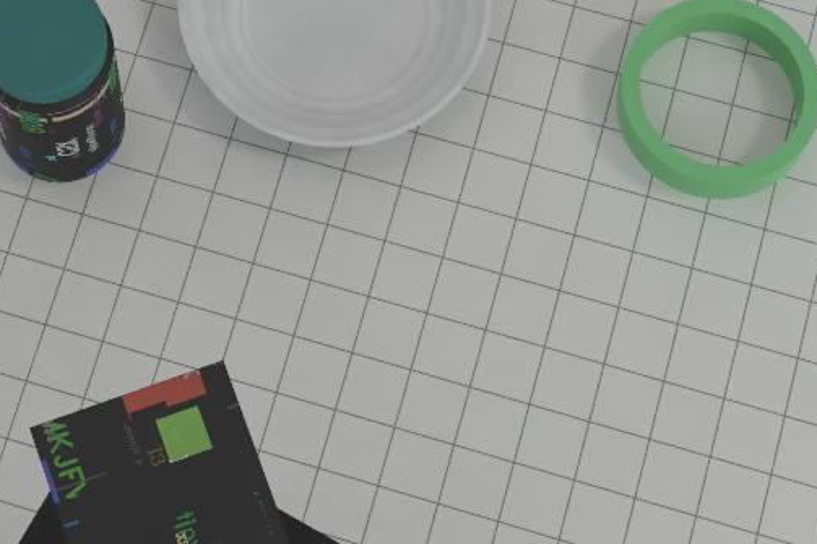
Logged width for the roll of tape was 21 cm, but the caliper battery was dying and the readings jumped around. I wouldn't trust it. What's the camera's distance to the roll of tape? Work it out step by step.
True span ~ 9.1 cm
Edges: (626, 61), (812, 135)
Span in pixels = sqrt((812 - 626)**2 + (135 - 61)**2) = 200 px
Focal length ~ 2780 px
Distance from the camera = focal length * true span / span in pixels = 2780 * 9.1 / 200 = 126.5 cm
